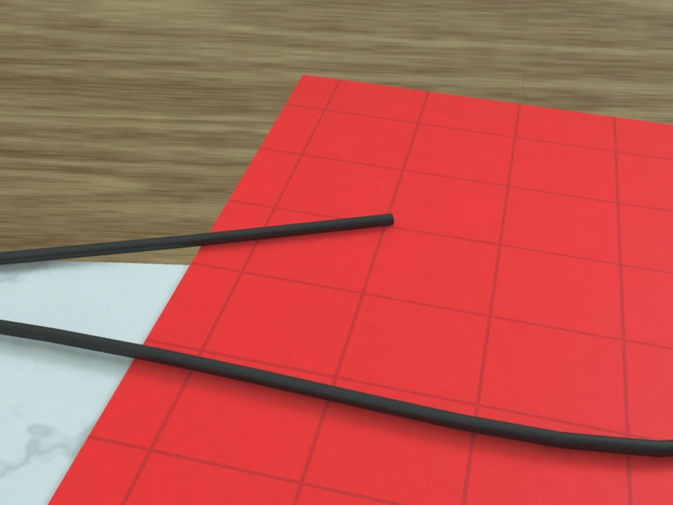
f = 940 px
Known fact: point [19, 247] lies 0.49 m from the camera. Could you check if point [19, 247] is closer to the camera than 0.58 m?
yes
